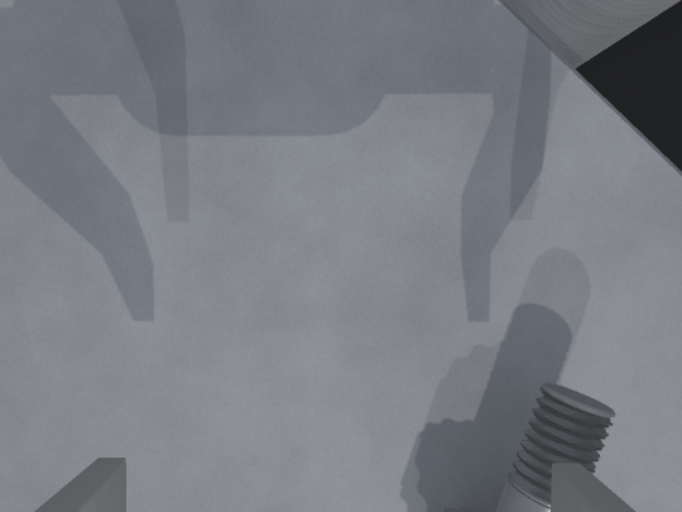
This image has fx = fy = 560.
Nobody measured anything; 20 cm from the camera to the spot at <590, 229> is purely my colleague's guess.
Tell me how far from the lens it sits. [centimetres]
17.5 cm.
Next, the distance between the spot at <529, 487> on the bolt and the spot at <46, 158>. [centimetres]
17.1 cm.
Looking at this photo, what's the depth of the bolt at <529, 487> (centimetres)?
15 cm.
